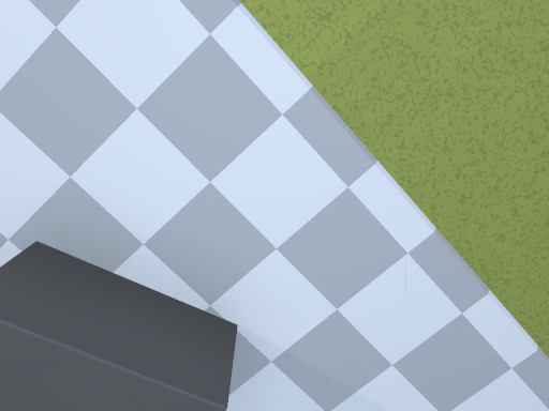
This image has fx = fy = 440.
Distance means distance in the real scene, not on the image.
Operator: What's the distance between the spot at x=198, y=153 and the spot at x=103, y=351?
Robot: 3.3 inches.
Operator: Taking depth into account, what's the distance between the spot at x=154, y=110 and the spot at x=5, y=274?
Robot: 3.3 inches.
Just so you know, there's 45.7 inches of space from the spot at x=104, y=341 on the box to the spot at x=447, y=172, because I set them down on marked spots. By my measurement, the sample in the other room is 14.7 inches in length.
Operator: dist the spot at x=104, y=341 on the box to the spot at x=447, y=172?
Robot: 45.7 inches.
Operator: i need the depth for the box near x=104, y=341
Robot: 6.6 inches.
